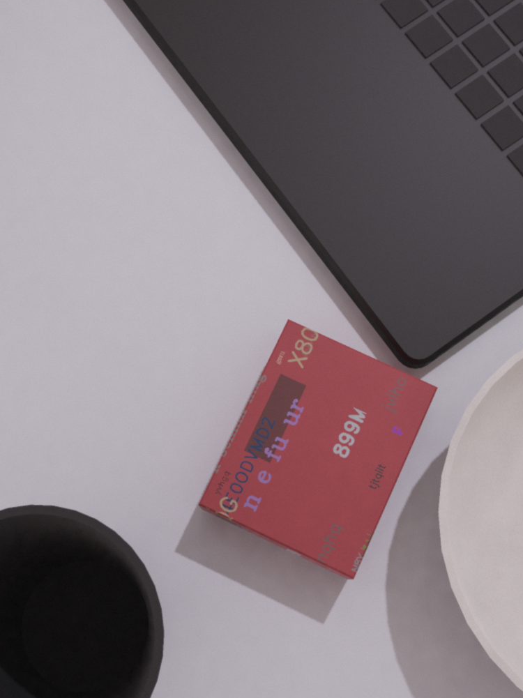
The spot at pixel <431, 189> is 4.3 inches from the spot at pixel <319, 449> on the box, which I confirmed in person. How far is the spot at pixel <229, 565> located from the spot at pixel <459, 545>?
3.2 inches
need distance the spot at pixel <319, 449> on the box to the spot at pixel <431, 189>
4.3 inches
